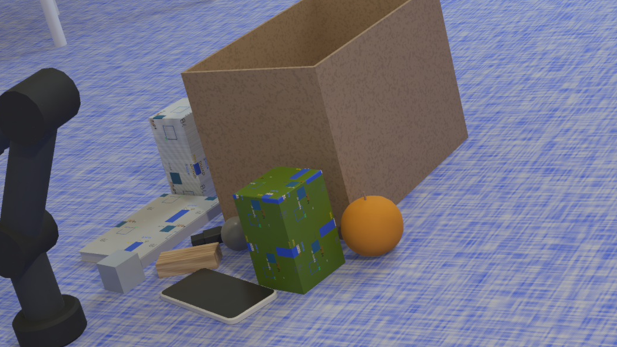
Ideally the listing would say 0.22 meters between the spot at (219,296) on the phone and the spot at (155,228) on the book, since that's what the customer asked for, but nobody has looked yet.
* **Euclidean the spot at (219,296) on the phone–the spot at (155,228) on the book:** 0.25 meters
